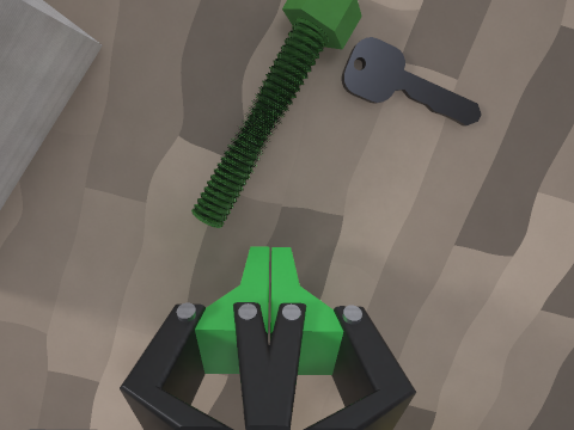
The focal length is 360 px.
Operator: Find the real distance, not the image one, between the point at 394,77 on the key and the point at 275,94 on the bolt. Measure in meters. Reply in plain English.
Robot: I get 0.041 meters.
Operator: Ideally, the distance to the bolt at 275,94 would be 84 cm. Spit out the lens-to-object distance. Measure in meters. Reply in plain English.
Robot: I'd say 0.107 meters.
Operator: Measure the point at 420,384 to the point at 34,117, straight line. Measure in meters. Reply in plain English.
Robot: 0.172 meters or so.
